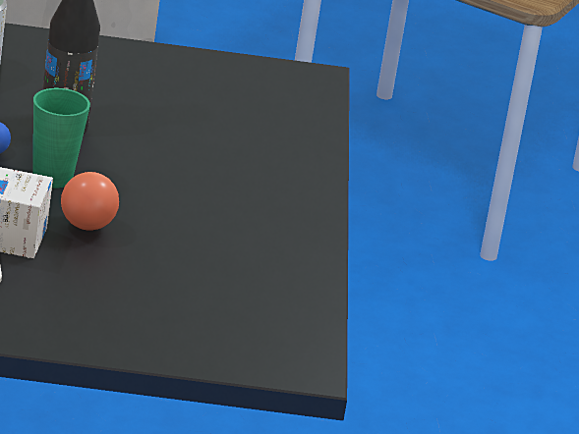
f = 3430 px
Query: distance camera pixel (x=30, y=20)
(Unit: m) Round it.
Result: That's 6m.
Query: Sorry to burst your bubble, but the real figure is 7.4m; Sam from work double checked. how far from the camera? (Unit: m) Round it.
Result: It's 7.4m.
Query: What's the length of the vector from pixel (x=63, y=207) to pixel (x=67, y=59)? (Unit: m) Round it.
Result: It comes to 0.3m.
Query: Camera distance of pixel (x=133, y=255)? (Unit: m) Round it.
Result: The camera is 4.9m from pixel (x=133, y=255).
